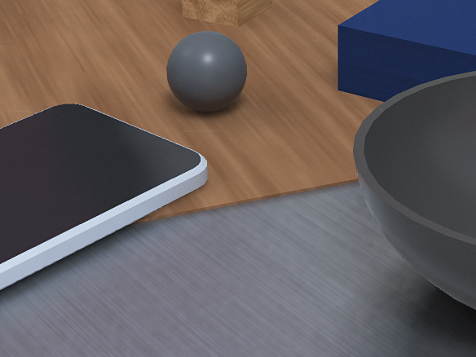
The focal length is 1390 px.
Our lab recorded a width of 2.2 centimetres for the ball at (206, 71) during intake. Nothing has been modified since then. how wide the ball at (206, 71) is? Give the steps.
True span = 2.2 cm (given)
There's nothing to calculate: the width is 2.2 cm.
